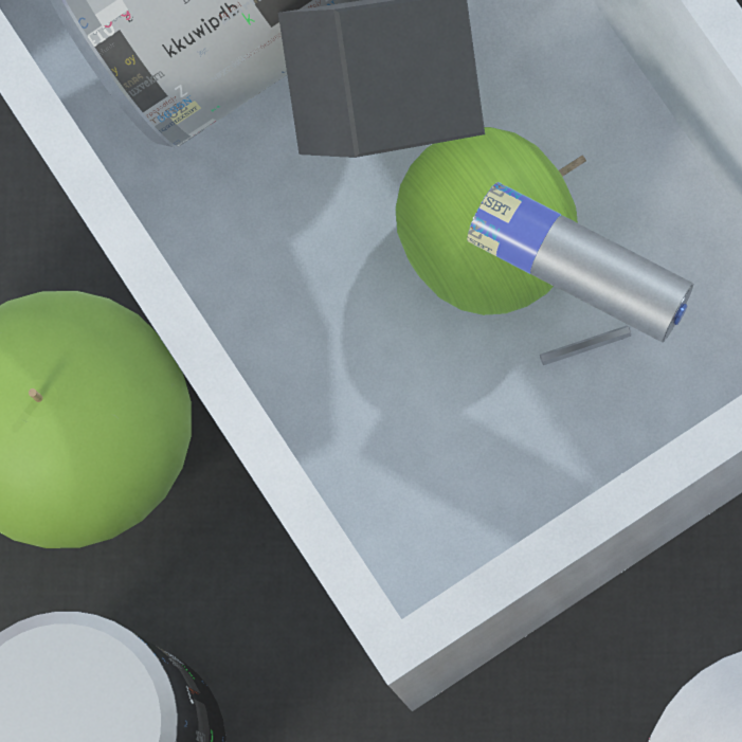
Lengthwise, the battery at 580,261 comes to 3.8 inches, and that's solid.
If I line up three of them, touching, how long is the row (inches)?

11.4

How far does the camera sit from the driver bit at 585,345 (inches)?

49.5

